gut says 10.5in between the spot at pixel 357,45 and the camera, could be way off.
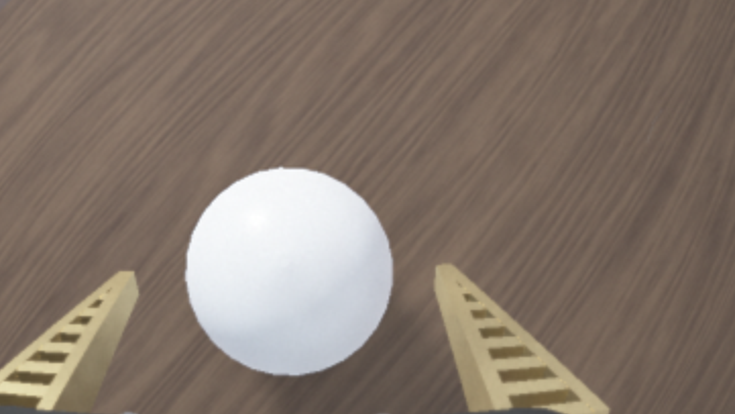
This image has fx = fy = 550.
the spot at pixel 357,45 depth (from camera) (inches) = 9.1
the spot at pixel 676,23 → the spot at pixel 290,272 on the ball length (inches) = 9.8
